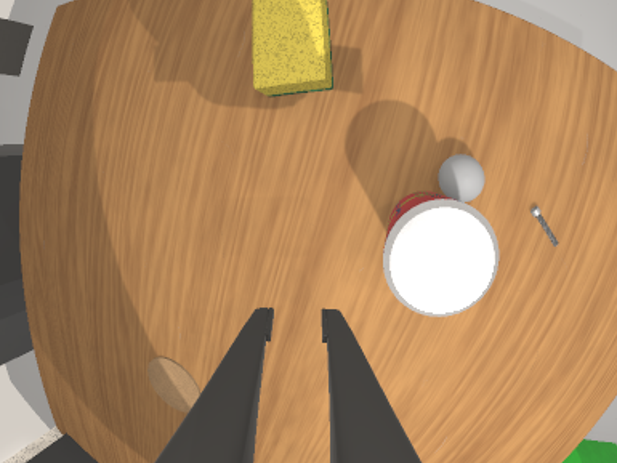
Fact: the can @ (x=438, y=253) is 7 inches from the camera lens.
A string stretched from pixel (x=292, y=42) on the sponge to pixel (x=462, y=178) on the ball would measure 8 inches.
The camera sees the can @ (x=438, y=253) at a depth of 7 inches.
